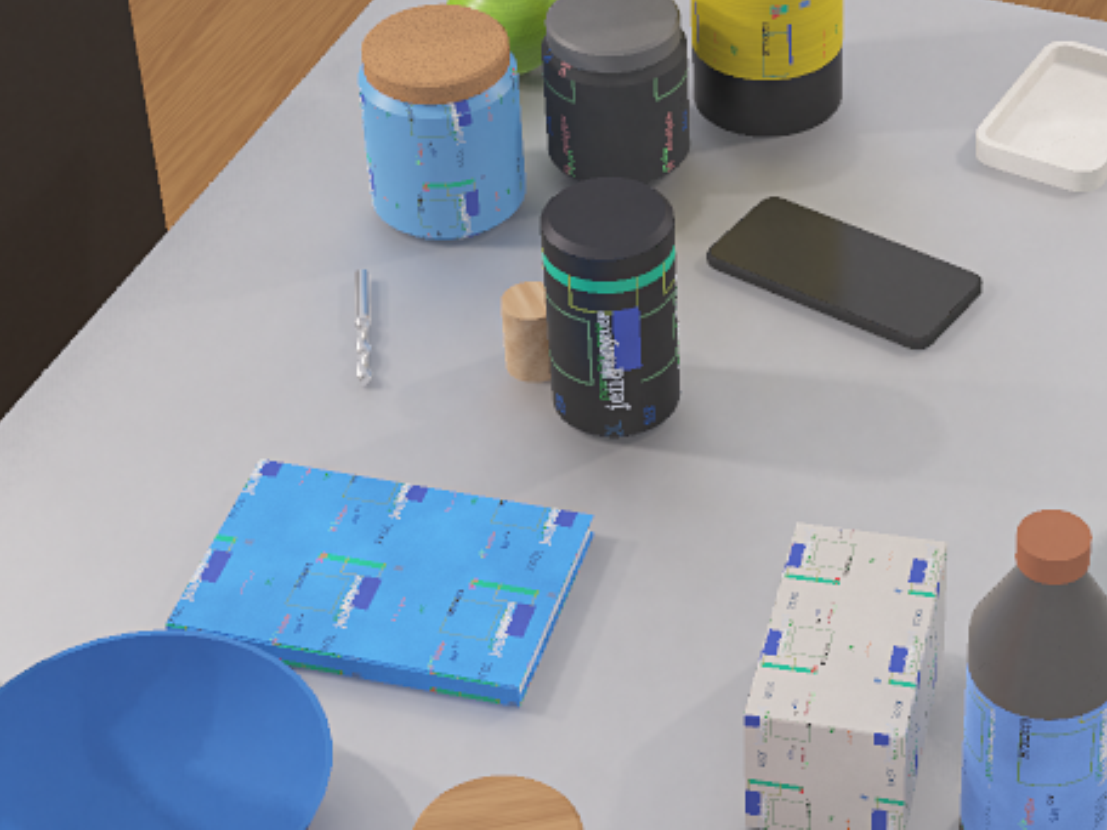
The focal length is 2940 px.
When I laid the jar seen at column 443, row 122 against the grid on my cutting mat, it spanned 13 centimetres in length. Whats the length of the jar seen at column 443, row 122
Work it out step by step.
True span = 13.0 cm, as given
There's nothing to calculate: the length is 13.0 cm.
